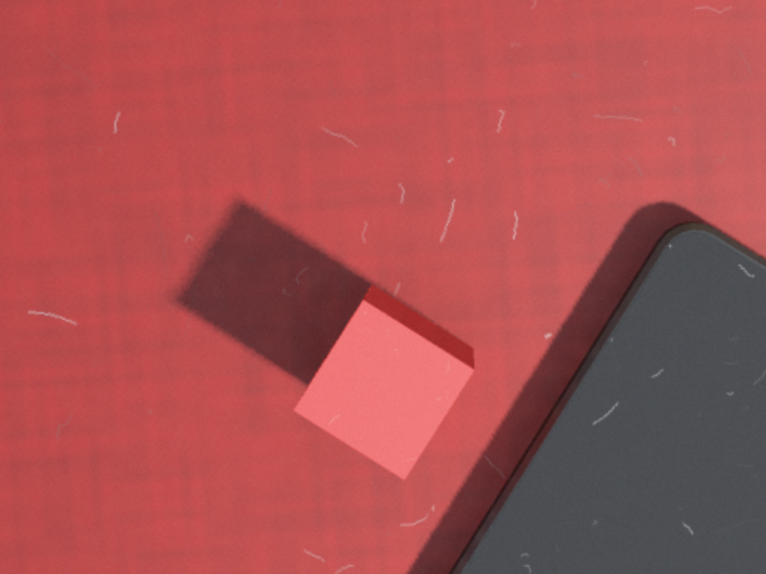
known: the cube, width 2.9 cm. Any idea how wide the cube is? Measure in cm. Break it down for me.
Physical size = 2.9 cm (from the question)
There's nothing to calculate: the width is 2.9 cm.
